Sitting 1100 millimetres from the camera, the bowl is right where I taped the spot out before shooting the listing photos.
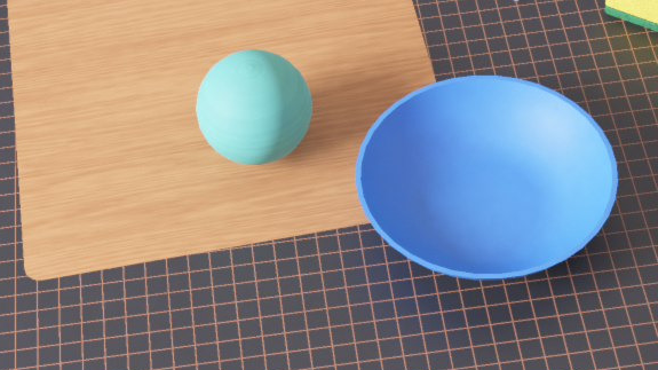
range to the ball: 1070 millimetres
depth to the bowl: 1100 millimetres
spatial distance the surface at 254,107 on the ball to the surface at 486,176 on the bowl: 167 millimetres
